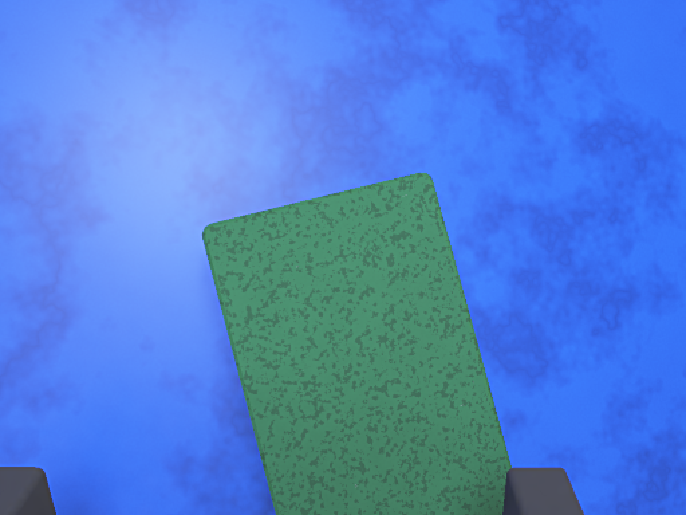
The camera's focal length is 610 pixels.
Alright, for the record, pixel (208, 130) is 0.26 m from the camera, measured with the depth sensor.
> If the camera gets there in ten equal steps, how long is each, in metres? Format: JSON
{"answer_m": 0.026}
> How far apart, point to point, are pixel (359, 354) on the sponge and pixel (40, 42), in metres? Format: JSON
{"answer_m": 0.182}
